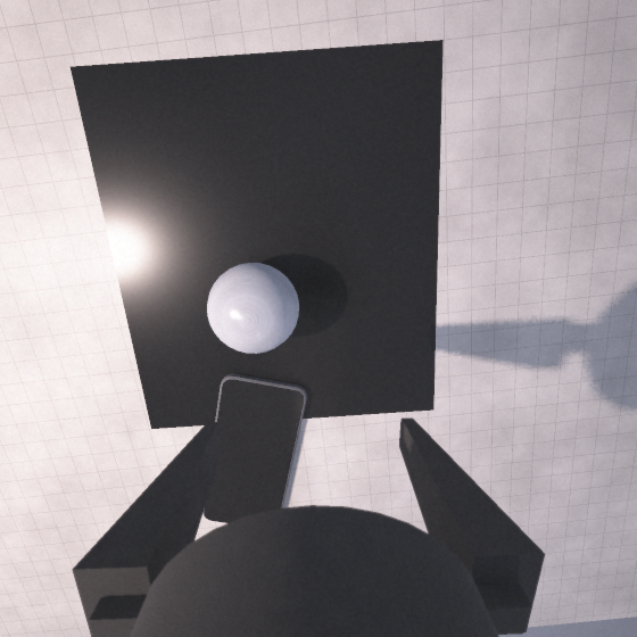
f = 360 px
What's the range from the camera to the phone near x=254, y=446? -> Estimated at 32.2 cm.
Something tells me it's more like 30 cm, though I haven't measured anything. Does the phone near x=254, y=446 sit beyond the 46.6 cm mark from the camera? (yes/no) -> No.
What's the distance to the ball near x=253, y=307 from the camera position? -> That's 22.9 cm.
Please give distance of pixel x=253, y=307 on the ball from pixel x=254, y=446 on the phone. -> It's about 15.4 cm.
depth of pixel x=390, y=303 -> About 29.6 cm from the camera.
